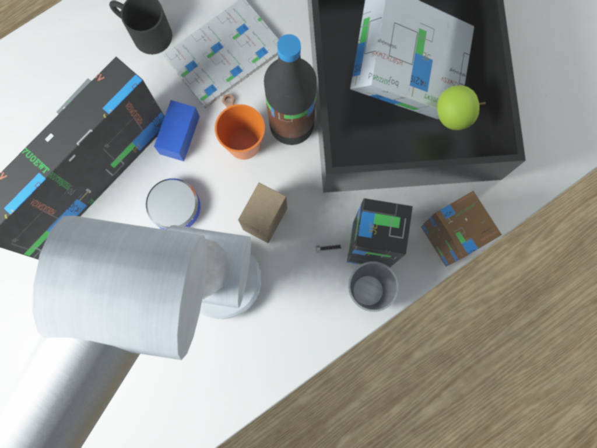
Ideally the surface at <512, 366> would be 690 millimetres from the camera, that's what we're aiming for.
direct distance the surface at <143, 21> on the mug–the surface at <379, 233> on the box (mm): 586
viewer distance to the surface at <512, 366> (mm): 1890
